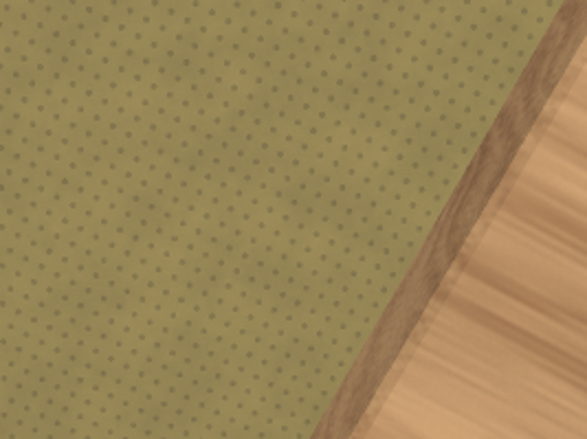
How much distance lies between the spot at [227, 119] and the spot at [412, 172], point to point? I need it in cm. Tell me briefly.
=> 19.3 cm or so.
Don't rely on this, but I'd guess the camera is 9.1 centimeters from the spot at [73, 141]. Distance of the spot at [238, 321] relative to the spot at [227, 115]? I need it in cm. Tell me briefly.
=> About 21.1 cm apart.
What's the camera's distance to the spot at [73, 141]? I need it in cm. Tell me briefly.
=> 111.2 cm.
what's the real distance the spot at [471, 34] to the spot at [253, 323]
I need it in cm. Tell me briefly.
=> ~35.8 cm
